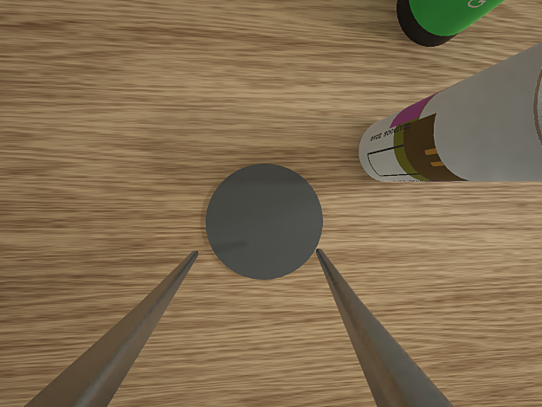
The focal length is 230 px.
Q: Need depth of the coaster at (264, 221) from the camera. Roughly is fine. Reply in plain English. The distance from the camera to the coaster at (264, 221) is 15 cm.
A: The distance from the camera to the coaster at (264, 221) is 15 cm.
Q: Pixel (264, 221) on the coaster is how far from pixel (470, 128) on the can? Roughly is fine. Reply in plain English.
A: The 3D distance between pixel (470, 128) on the can and pixel (264, 221) on the coaster comes to 11 cm.
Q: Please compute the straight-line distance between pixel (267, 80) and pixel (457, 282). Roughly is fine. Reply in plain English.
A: The Euclidean distance from pixel (267, 80) to pixel (457, 282) measures 19 cm.
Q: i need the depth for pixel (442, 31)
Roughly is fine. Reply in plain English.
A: The depth of pixel (442, 31) is 14 cm.
